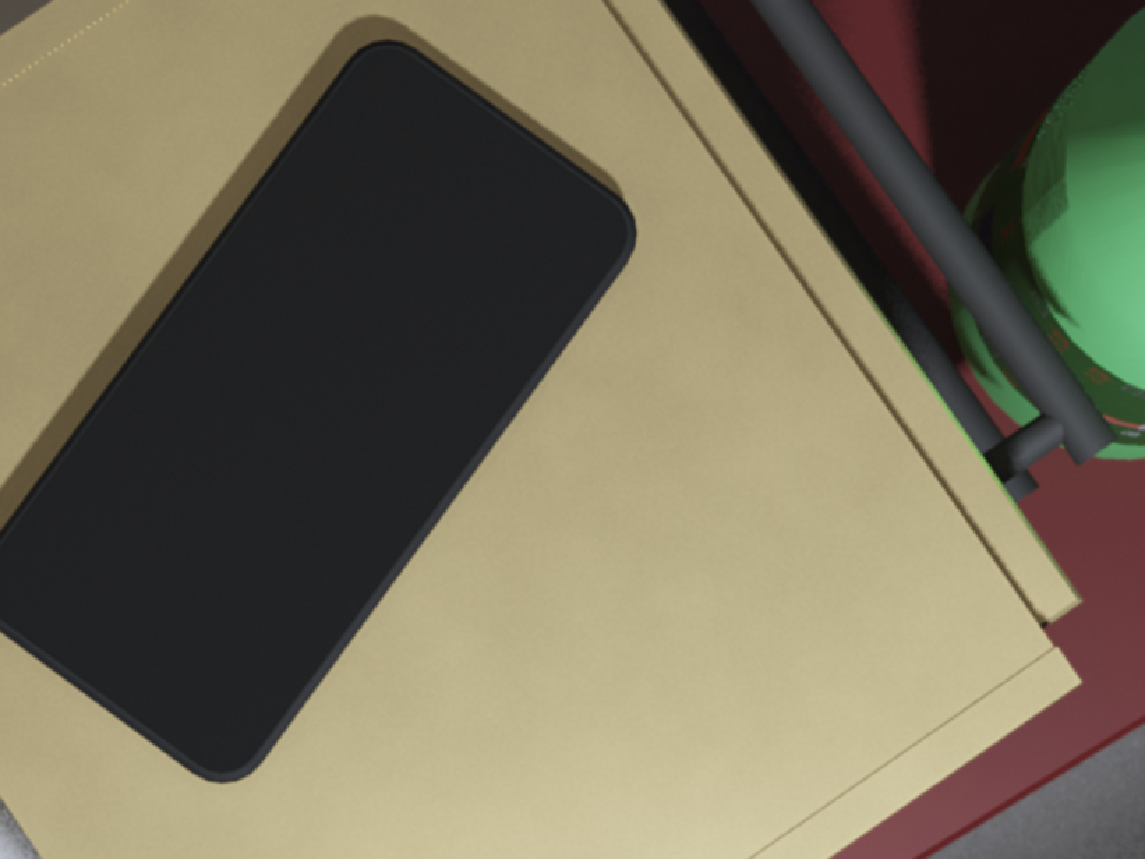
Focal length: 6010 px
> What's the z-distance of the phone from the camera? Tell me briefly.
1.22 m or so.
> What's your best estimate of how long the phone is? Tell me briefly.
It measures roughly 0.15 m.
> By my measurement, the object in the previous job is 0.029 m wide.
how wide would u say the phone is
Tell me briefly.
Just about 0.07 m.
